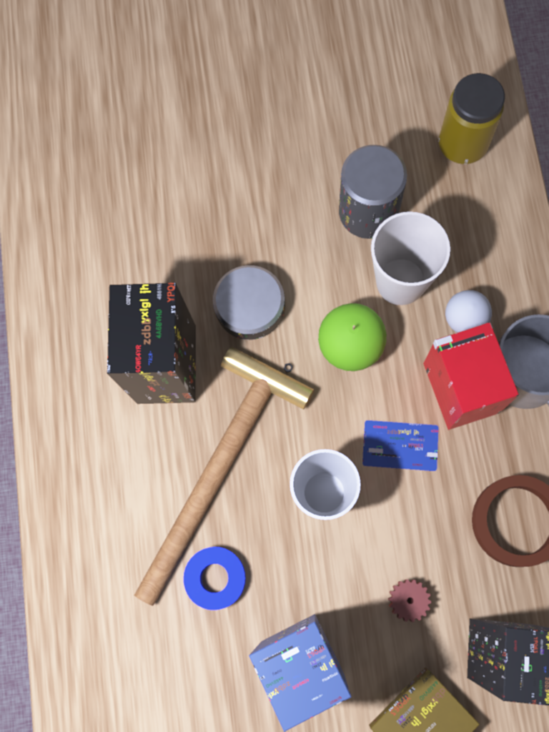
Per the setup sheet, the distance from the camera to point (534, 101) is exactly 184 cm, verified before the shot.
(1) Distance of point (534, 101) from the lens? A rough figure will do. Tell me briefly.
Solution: The answer is 184 cm.
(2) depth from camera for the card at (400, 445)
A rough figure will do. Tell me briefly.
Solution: 104 cm.
